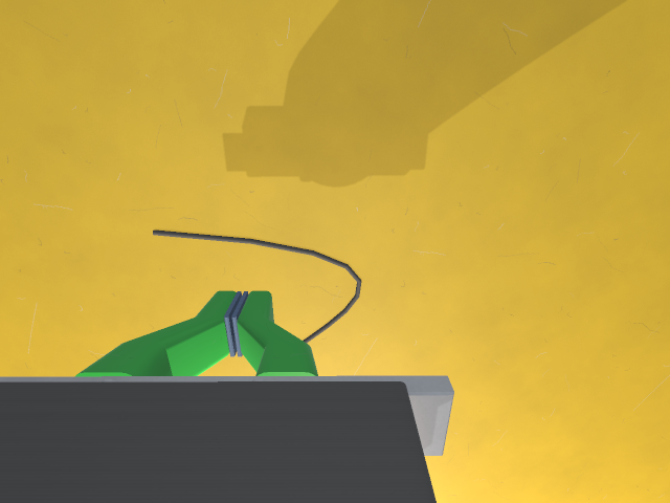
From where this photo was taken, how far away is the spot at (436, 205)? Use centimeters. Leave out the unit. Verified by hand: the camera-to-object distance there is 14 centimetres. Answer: 14
